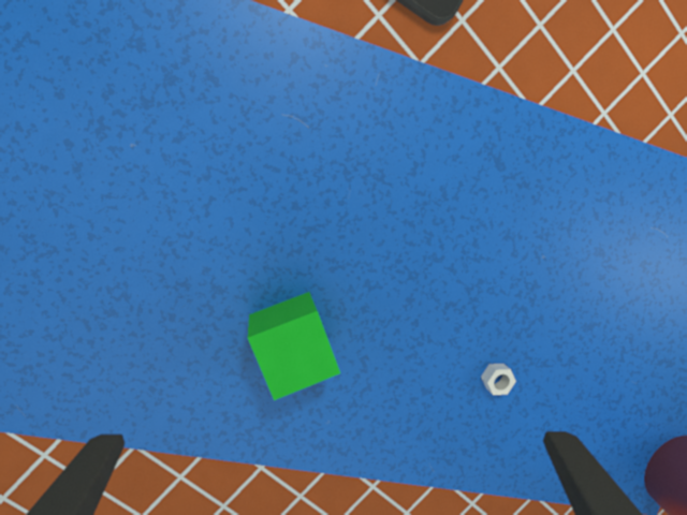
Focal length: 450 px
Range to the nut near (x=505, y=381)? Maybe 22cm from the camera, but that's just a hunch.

~27.4cm

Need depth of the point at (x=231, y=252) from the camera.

~23.4cm

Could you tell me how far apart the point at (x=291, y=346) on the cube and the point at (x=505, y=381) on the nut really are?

~14.2cm

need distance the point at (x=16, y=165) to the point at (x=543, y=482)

~35.5cm

